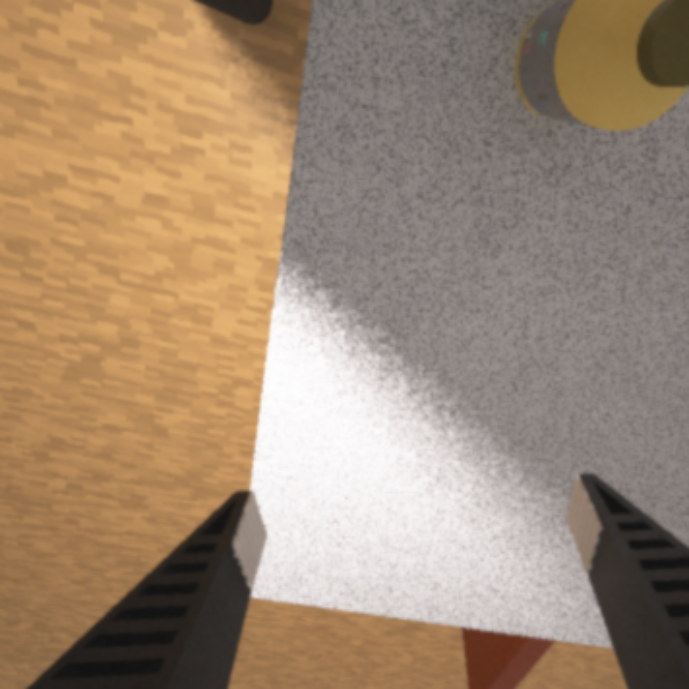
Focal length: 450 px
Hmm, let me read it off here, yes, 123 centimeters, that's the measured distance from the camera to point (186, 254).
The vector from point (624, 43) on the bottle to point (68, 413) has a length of 166 centimeters.
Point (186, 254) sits 123 centimeters from the camera.
